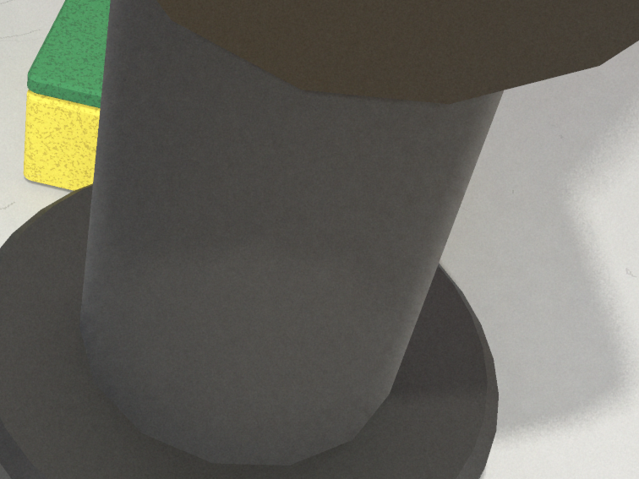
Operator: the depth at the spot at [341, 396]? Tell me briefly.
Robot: The depth is 0.263 metres.
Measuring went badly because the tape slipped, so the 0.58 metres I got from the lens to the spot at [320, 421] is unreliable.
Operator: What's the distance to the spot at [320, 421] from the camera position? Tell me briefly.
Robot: It's roughly 0.265 metres from the lens.
